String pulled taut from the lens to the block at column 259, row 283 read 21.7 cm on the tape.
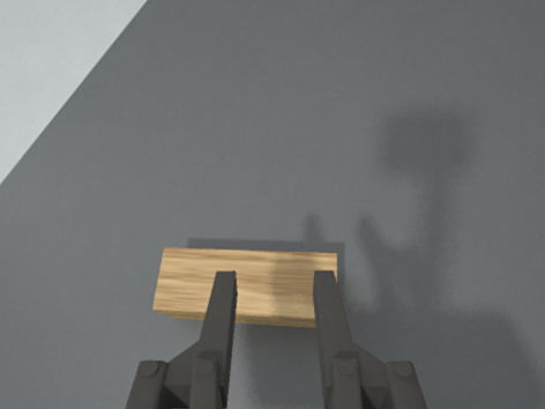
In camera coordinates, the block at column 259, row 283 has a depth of 21.7 cm.
